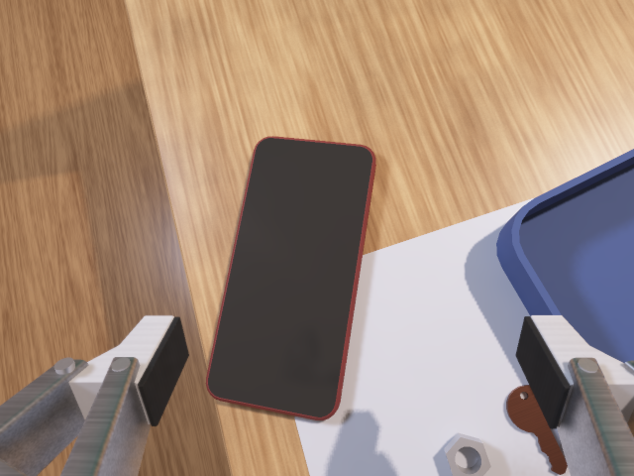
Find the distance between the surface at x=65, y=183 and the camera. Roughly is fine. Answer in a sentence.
The distance from the camera to the surface at x=65, y=183 is 106 cm.
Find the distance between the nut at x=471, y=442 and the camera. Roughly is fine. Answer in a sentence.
Measured from the camera, the nut at x=471, y=442 is 22 cm away.
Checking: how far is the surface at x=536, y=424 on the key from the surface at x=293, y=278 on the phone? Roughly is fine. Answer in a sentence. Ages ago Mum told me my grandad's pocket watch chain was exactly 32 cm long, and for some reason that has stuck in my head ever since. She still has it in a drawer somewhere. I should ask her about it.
The distance from the surface at x=536, y=424 on the key to the surface at x=293, y=278 on the phone is 15 cm.
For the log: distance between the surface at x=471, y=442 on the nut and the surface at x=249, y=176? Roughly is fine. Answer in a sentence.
Going straight from the surface at x=471, y=442 on the nut to the surface at x=249, y=176 covers 19 cm.
